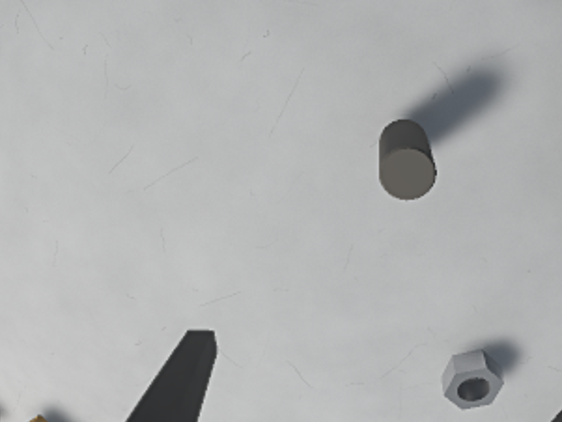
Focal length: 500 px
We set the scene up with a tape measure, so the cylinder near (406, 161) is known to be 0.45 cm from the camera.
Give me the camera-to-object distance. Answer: 0.45 cm can't be right. It looks like about 19.1 cm.
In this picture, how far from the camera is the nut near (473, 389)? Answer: About 28 cm
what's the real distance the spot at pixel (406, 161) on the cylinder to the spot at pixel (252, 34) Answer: About 9.5 cm
